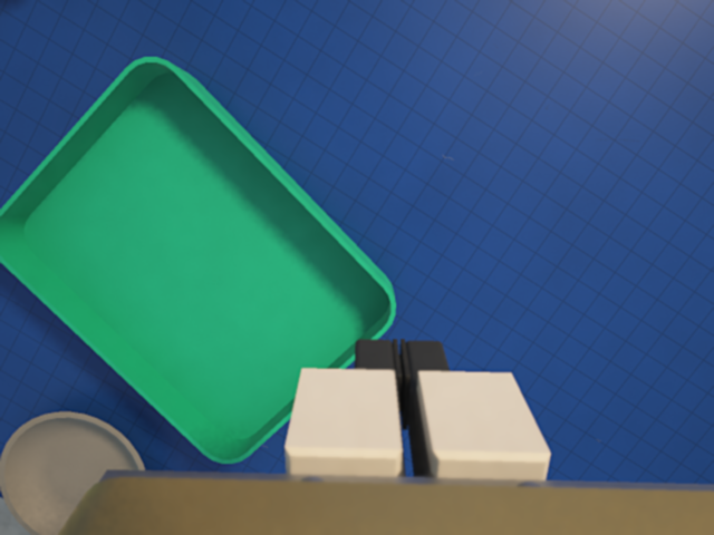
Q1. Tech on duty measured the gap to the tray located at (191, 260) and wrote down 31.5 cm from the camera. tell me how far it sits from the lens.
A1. No need to estimate: it's 31.5 cm.

